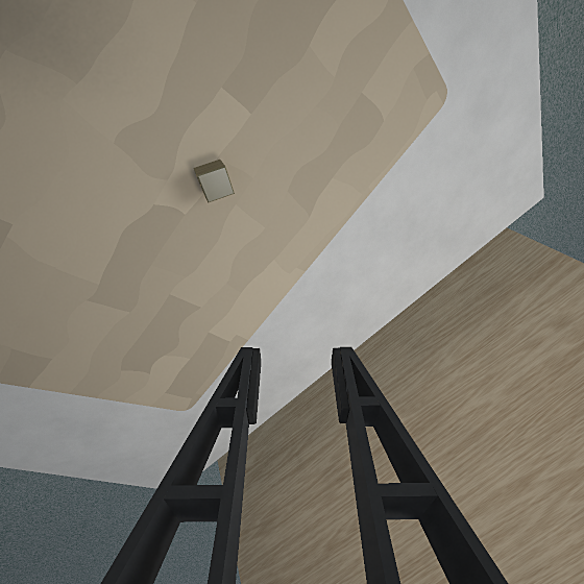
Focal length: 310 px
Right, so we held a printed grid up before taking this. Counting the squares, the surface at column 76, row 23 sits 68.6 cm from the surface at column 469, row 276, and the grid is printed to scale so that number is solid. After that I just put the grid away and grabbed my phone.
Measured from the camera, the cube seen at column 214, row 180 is 27.4 cm away.
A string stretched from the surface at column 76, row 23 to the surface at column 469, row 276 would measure 68.6 cm.
